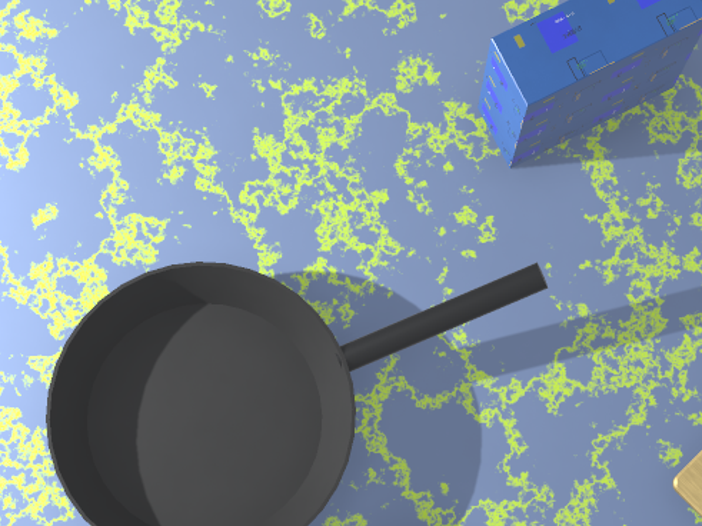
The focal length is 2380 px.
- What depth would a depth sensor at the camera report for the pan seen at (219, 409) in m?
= 1.89
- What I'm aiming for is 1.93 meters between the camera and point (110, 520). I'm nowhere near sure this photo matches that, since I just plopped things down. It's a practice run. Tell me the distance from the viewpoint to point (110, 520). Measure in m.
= 1.85
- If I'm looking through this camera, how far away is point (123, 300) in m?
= 1.87
